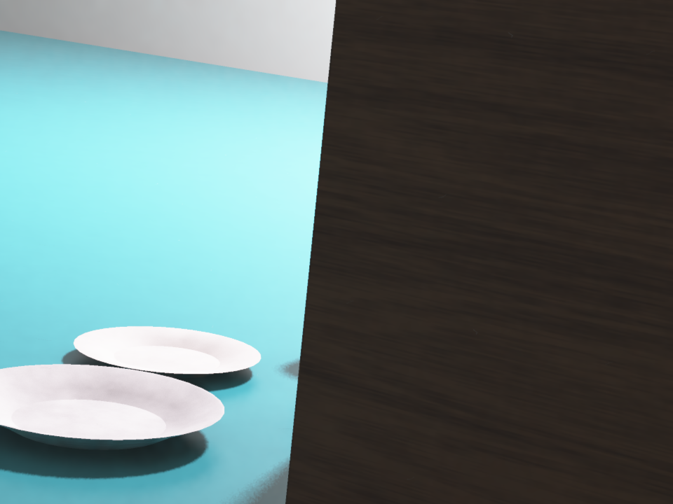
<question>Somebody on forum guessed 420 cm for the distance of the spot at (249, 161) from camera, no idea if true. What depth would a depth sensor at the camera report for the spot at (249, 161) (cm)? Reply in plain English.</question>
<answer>The camera depth at the spot at (249, 161) is 338 cm.</answer>
